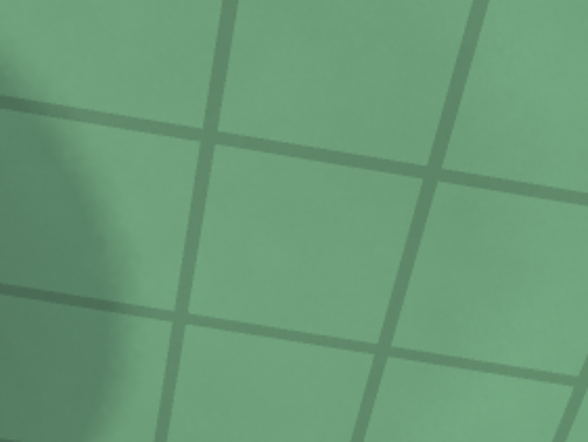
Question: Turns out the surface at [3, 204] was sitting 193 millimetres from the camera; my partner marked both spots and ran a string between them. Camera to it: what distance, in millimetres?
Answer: That's 193 millimetres.

